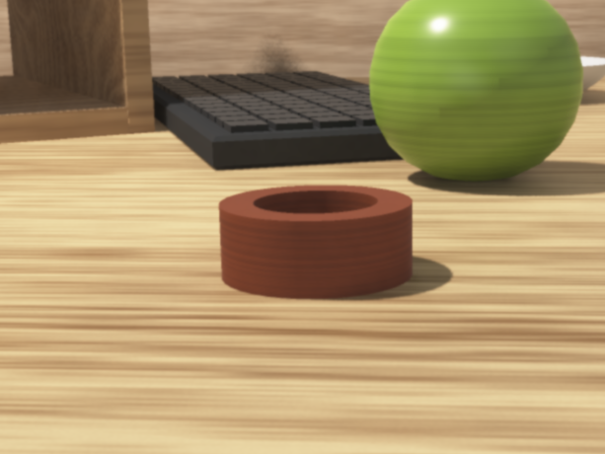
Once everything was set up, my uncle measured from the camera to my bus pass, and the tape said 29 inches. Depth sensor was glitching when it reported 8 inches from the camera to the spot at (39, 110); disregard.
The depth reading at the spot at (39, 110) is 23 inches.
